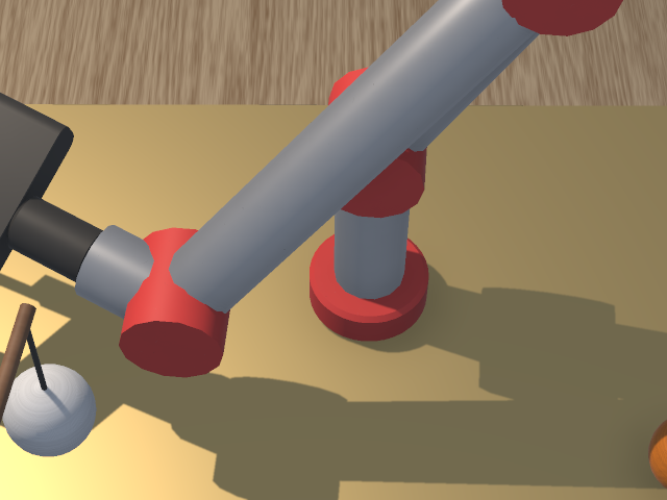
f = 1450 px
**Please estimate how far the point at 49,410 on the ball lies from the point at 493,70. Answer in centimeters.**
about 34.7 centimetres

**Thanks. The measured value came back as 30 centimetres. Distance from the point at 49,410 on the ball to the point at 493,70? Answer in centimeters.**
30 centimetres

